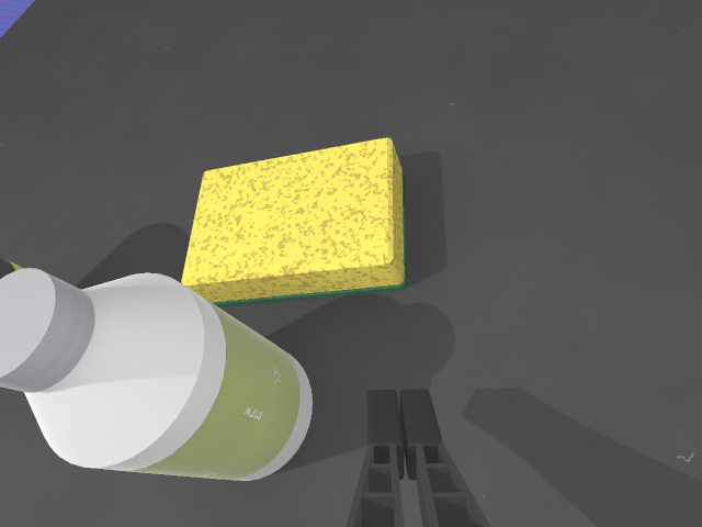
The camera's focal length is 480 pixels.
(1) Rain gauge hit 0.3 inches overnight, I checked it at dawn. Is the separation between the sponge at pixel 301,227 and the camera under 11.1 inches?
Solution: yes
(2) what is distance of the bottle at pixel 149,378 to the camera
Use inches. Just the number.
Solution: 5.3
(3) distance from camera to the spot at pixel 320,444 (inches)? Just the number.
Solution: 8.4
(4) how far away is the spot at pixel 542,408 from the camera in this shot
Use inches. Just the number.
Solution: 7.6
